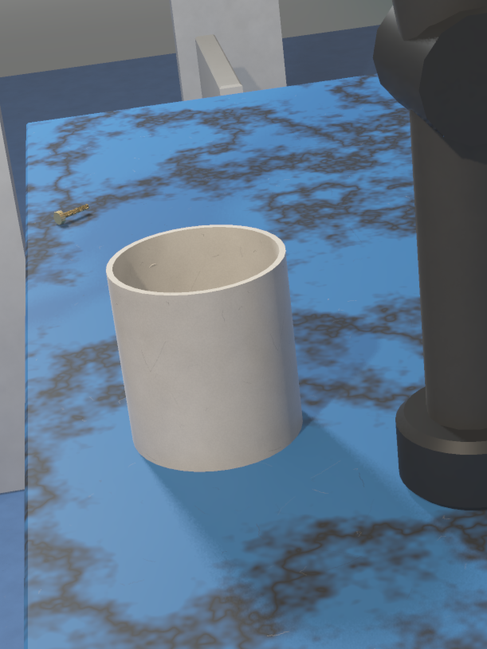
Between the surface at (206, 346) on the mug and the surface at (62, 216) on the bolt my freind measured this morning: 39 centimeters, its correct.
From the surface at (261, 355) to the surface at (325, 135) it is 51 centimeters.
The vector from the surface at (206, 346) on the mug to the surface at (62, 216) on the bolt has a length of 39 centimeters.
